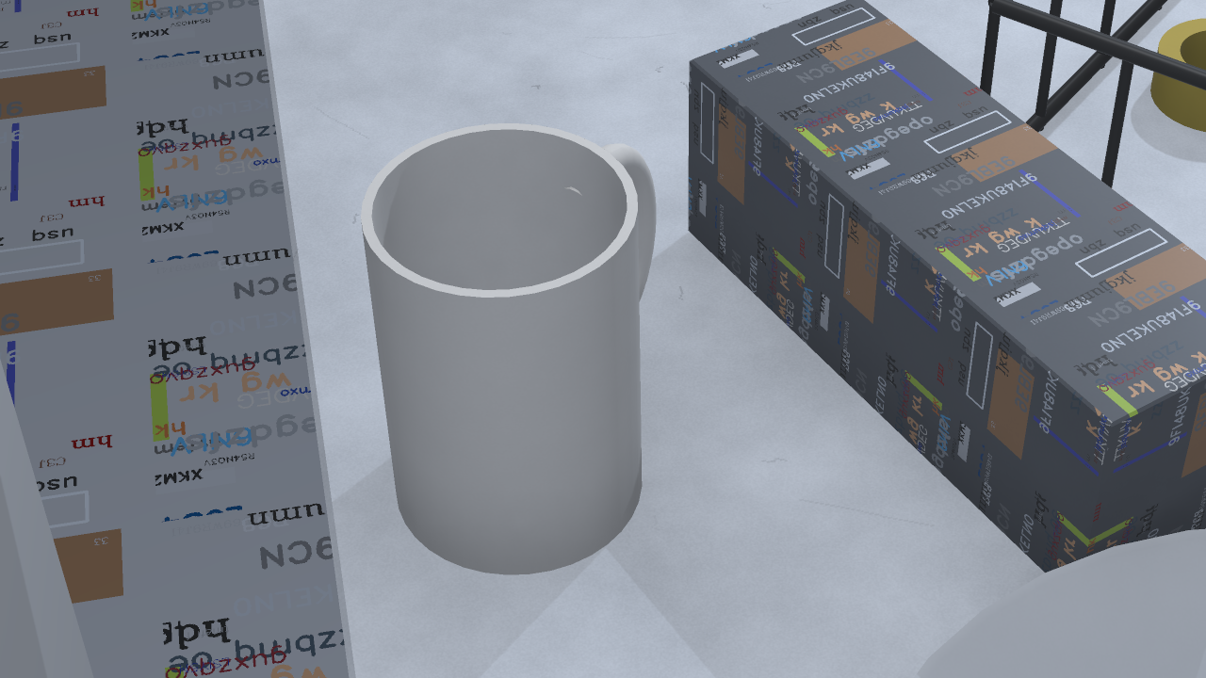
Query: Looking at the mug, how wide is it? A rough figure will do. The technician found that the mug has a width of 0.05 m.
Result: 0.05 m.
